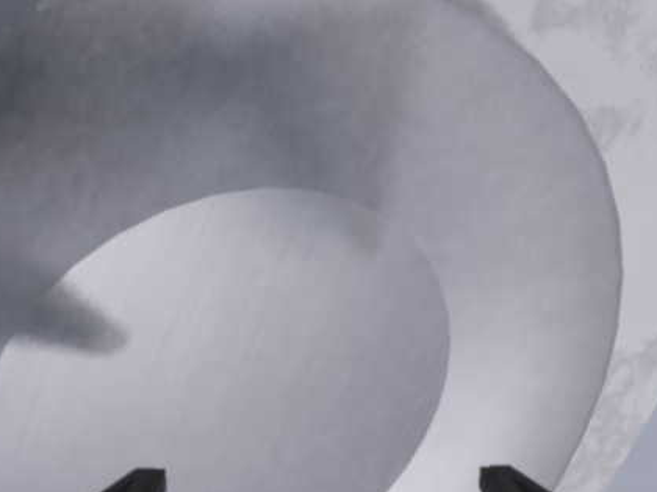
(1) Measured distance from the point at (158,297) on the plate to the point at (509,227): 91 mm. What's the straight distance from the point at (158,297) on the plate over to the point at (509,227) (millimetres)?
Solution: 91 mm.
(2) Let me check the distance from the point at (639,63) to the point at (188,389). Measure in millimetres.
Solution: 151 mm.
